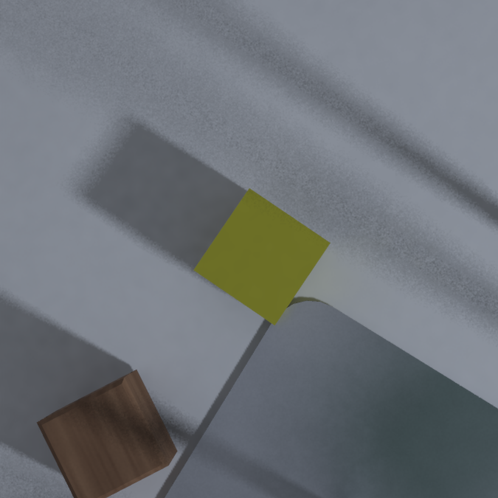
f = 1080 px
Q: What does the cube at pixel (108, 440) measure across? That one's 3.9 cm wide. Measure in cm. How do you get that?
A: Actual span ≈ 3.9 cm (your figure)
So the width is 3.9 cm.
